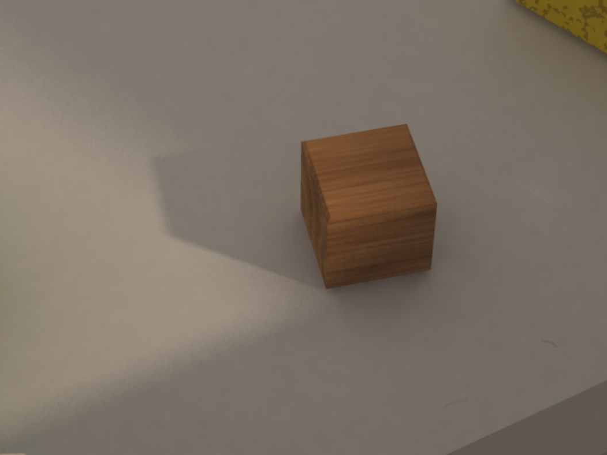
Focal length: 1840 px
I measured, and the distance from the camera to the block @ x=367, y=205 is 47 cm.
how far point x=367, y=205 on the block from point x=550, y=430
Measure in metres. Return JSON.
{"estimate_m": 0.118}
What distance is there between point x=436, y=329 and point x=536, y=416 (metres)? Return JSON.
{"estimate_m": 0.113}
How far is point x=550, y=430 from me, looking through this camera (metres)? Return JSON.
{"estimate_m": 0.366}
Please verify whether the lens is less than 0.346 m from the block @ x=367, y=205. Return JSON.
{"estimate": false}
